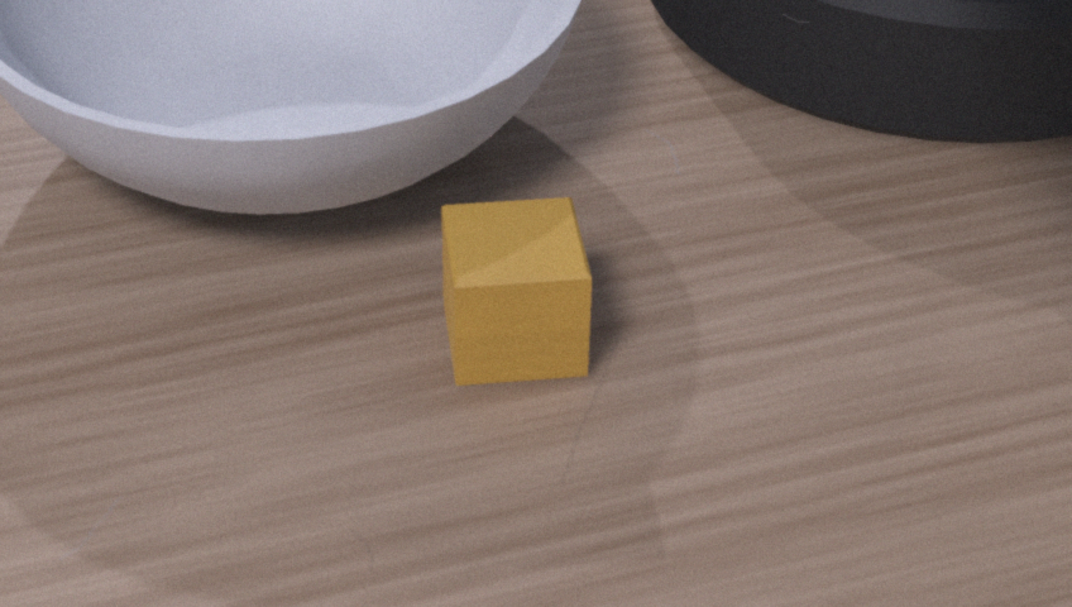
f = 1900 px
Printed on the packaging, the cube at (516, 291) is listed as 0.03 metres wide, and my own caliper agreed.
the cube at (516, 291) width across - 0.03 metres.
